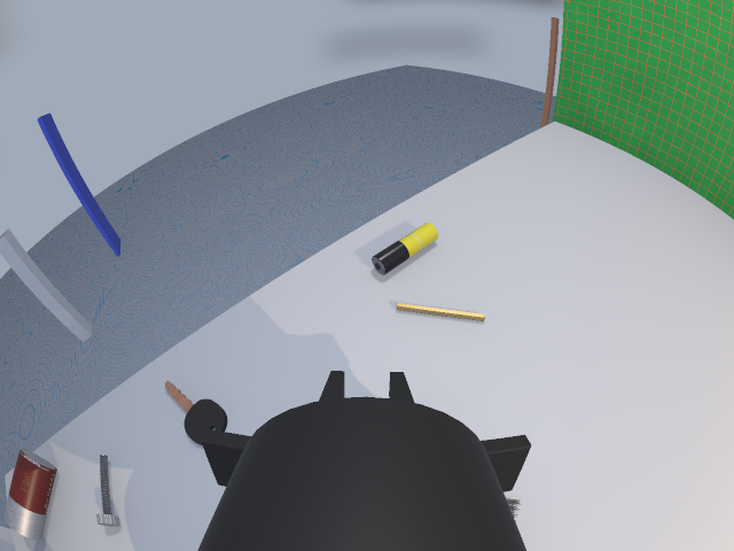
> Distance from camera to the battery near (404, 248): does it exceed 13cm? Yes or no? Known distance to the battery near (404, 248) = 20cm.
yes
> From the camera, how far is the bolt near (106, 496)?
10cm
